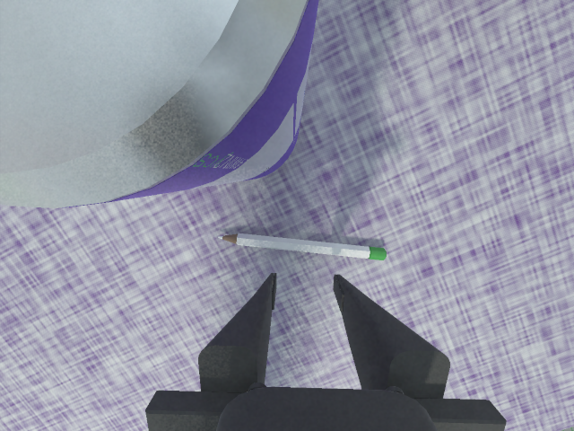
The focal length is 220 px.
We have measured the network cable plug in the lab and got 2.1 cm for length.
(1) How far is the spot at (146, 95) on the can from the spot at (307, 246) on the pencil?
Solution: About 12.8 cm
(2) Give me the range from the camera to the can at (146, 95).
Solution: About 2 cm
